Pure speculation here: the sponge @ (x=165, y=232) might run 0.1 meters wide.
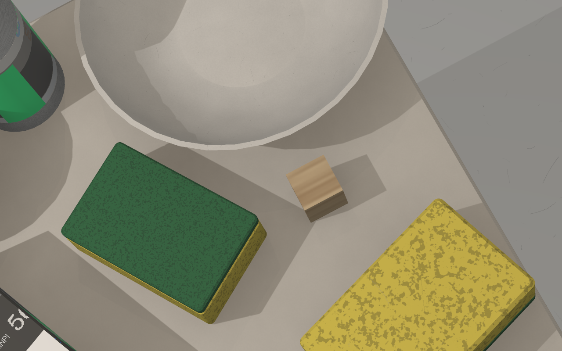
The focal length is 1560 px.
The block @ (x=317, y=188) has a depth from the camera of 0.83 meters.
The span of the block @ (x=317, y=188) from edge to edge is 0.02 meters.
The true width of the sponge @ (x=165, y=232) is 0.06 meters.
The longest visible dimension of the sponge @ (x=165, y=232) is 0.1 meters.
